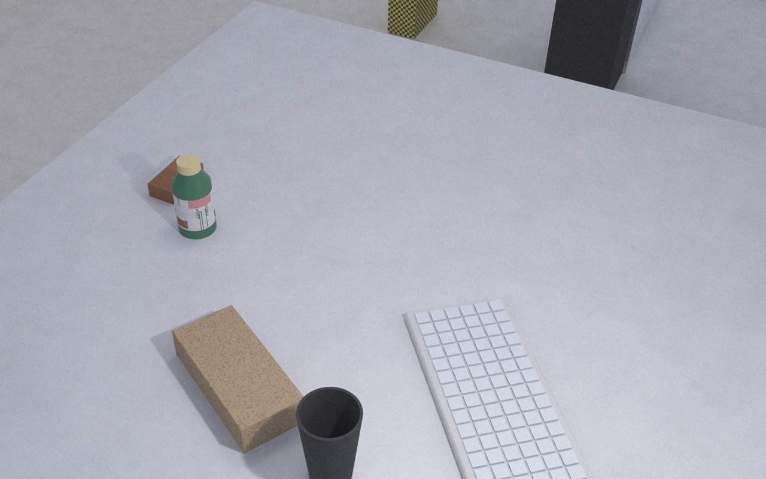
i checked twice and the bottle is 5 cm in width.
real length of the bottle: 11.9 cm
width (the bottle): 5 cm
